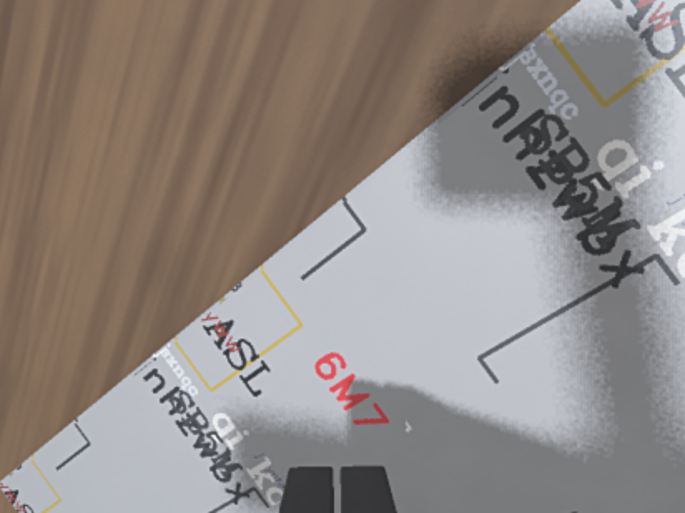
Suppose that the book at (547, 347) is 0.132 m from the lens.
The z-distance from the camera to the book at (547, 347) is 0.132 m.
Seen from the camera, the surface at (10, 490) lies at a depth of 0.214 m.
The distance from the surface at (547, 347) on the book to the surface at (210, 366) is 0.087 m.
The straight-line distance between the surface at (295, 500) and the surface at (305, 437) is 0.063 m.
